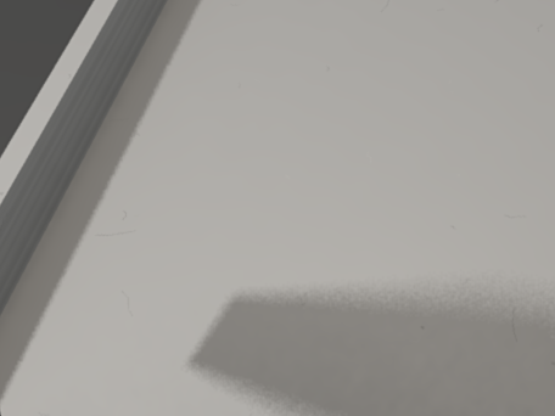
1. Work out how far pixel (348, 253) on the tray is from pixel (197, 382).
5.2 cm
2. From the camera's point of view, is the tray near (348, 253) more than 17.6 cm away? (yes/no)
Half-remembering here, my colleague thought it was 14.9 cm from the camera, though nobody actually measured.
No
